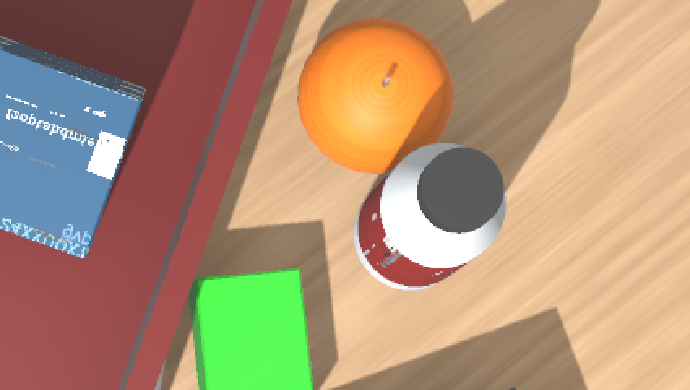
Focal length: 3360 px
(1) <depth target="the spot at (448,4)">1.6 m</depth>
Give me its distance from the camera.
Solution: 1.6 m.
